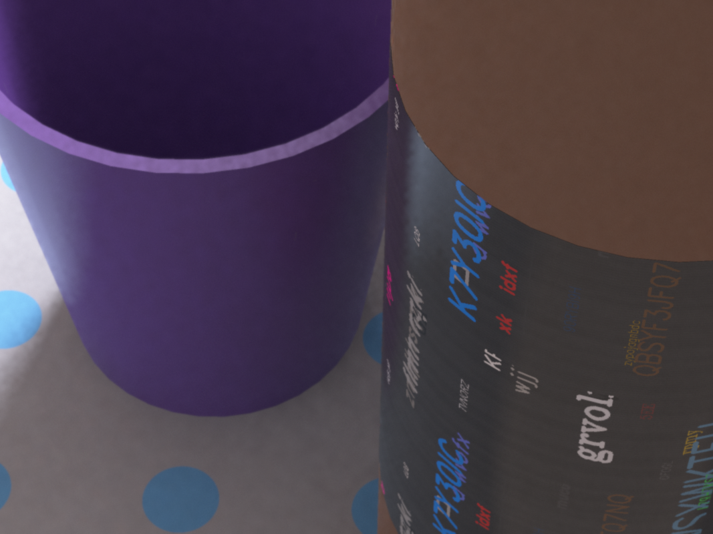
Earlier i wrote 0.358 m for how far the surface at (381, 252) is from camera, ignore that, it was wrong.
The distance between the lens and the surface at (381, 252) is 0.459 m.
